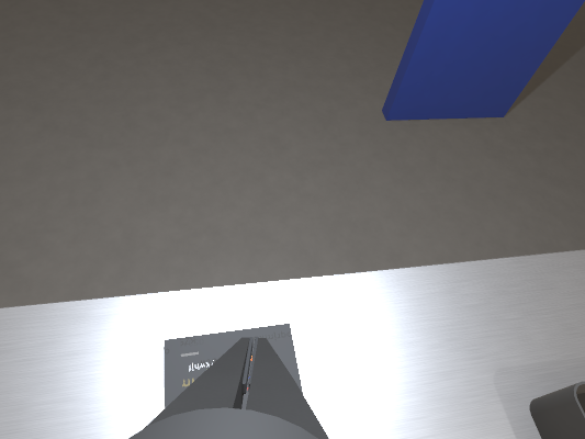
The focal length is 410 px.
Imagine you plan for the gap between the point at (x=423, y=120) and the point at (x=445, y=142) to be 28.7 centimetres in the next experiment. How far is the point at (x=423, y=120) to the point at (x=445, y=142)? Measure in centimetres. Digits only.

14.6

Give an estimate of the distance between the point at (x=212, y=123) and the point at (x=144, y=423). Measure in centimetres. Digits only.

140

